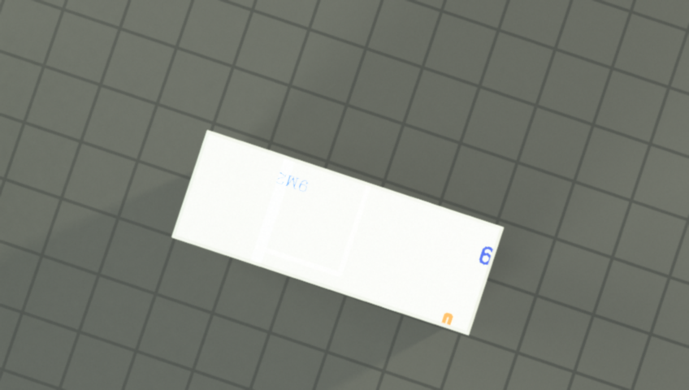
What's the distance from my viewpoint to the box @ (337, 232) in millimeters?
459 millimetres
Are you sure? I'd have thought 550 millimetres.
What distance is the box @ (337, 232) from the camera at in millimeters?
459 millimetres
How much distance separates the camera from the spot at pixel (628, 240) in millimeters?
549 millimetres
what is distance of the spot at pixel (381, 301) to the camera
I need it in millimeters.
458 millimetres
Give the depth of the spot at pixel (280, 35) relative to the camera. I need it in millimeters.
552 millimetres
